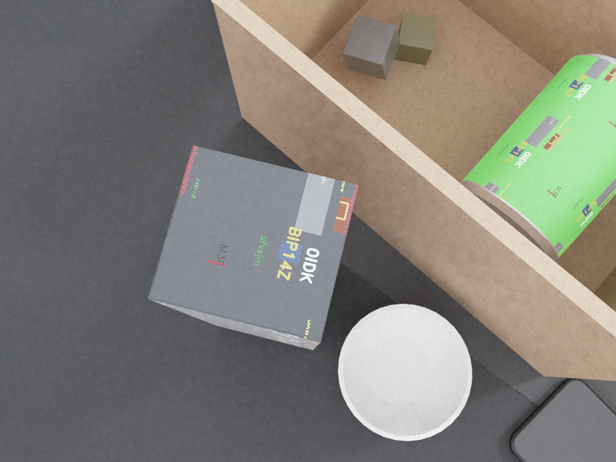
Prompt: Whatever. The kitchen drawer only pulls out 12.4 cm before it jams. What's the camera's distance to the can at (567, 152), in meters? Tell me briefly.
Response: Looks like 0.369 meters.

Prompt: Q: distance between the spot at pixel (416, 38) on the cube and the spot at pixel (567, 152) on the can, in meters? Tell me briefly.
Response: The distance is about 0.176 meters.

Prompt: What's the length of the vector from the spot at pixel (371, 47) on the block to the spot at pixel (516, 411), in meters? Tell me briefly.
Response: I'd say 0.283 meters.

